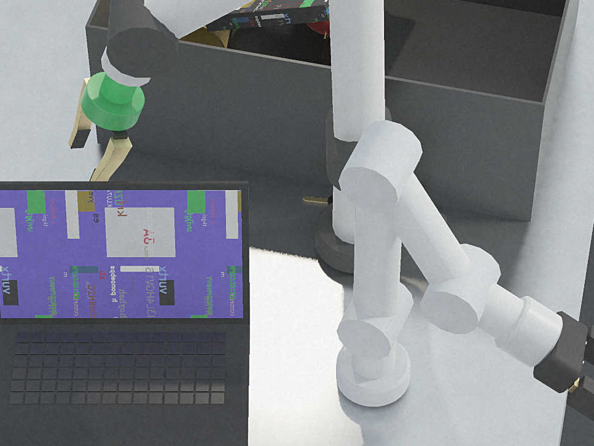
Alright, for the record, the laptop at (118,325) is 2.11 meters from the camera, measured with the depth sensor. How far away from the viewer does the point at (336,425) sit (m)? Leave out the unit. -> 2.04
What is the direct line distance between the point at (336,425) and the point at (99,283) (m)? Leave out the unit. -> 0.27
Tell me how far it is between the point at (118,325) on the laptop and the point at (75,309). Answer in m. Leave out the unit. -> 0.05
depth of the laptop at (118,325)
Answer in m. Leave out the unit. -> 2.11
